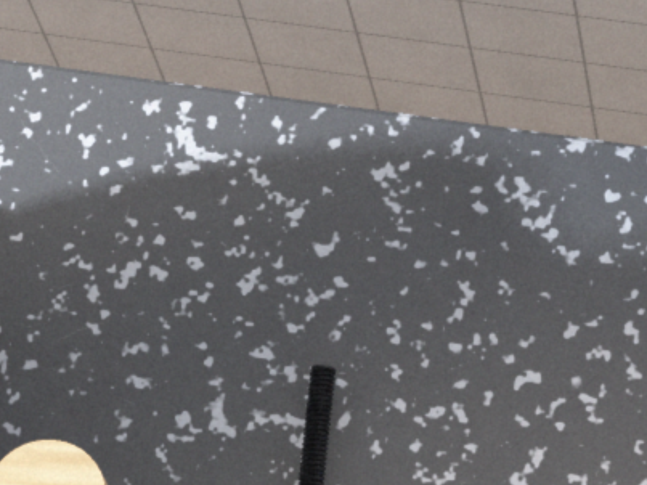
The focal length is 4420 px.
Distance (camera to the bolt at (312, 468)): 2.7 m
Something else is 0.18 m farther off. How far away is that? That would be 2.88 m.
